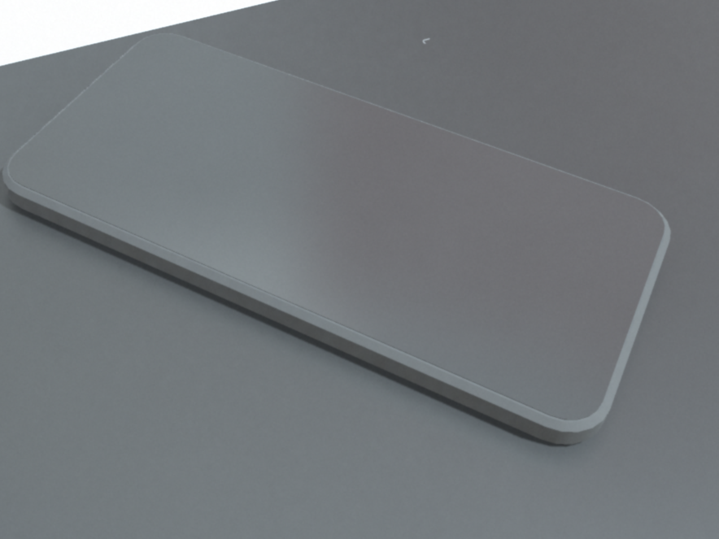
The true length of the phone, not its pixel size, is 6.3 in.
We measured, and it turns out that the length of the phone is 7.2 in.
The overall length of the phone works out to 7.2 in.
